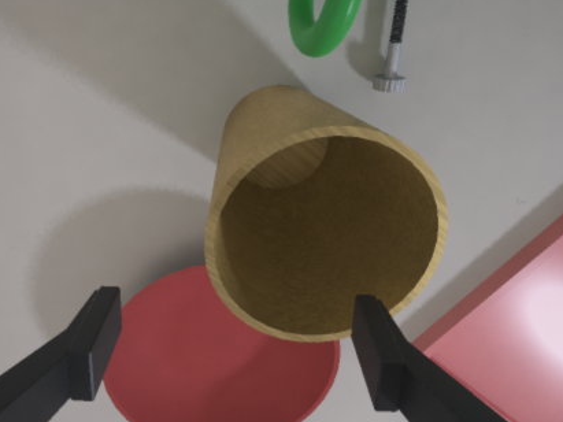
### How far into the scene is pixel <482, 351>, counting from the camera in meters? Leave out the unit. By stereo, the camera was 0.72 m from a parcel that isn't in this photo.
0.34

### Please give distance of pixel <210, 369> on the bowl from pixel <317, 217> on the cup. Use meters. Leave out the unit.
0.13

